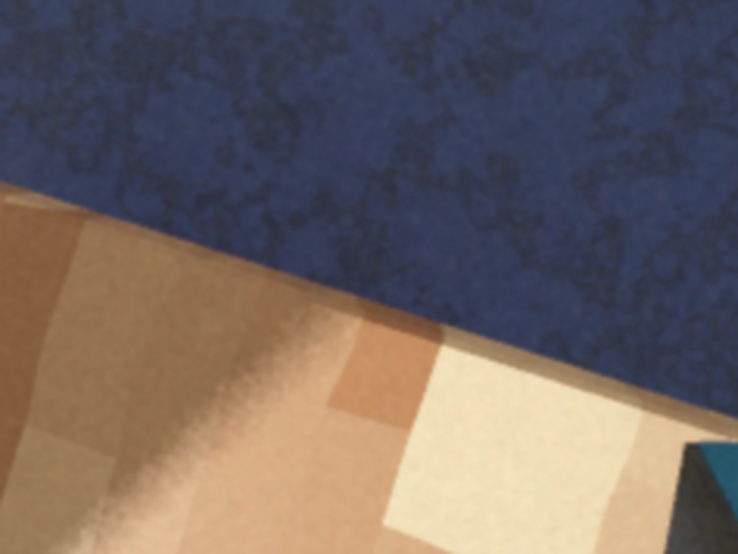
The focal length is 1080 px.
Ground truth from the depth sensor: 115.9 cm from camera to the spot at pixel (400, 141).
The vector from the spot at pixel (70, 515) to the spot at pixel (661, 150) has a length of 98.8 cm.
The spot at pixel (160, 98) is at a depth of 115.5 cm.
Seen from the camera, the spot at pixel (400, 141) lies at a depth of 115.9 cm.
